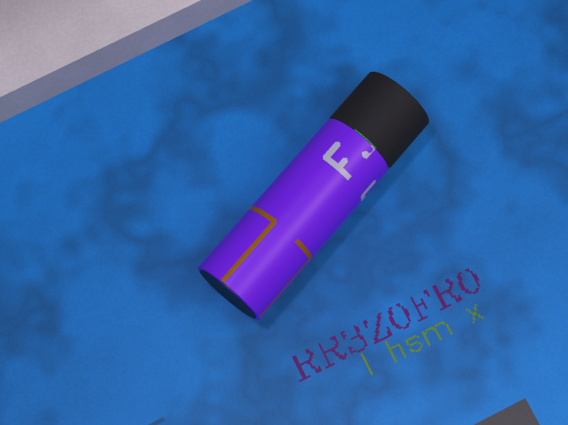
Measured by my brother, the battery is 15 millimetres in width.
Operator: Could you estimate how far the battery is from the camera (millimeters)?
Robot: 314 millimetres
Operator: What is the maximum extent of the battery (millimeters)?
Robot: 52 millimetres
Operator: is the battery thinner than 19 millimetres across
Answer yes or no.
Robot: Yes
